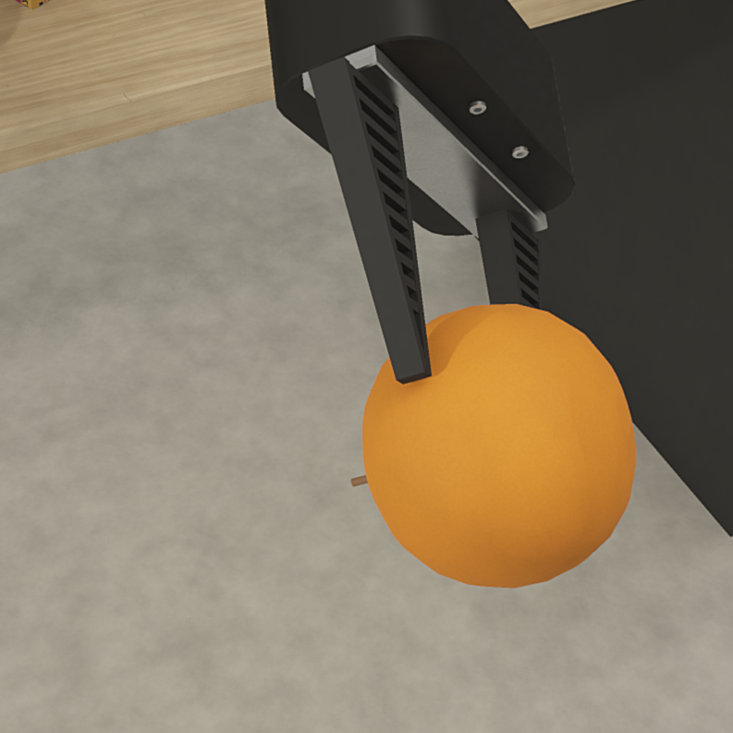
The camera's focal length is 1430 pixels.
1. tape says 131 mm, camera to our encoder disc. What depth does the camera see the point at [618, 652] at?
about 1553 mm
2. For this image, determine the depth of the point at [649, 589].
about 1613 mm
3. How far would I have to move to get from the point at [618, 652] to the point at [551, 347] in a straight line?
about 1232 mm
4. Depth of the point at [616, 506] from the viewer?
about 390 mm
